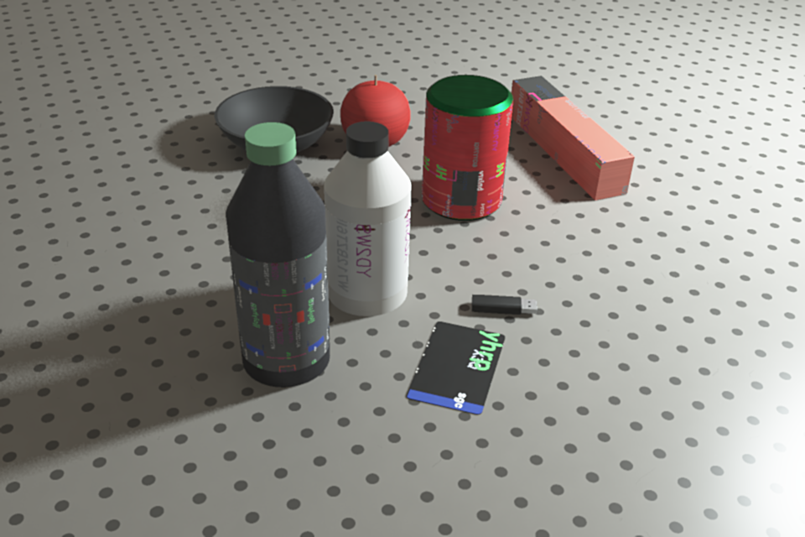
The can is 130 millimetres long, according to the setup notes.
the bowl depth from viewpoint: 952 millimetres
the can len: 130 millimetres
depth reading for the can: 768 millimetres
